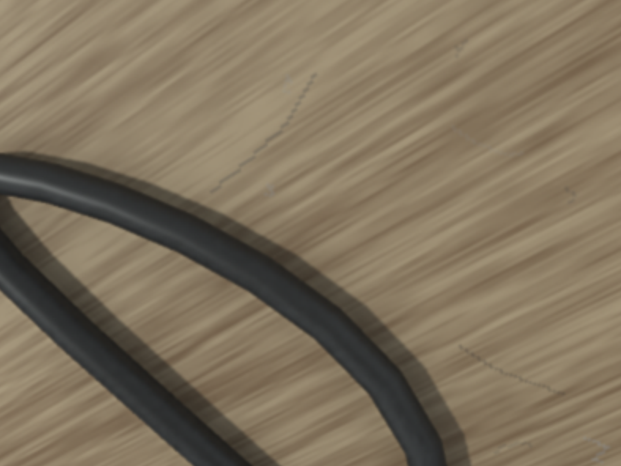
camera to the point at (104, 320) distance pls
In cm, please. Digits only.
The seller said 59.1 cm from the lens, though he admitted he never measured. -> 10
